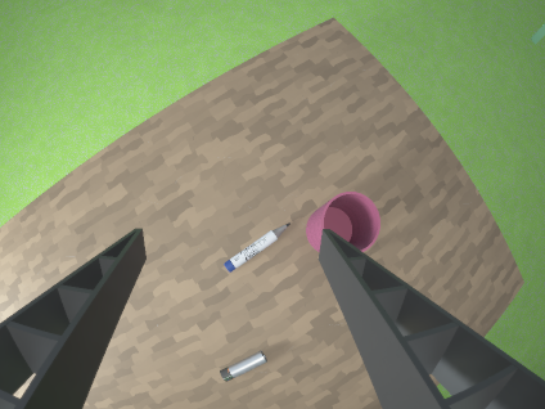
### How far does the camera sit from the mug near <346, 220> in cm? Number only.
44.9

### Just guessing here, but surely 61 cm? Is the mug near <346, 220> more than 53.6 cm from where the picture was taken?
no

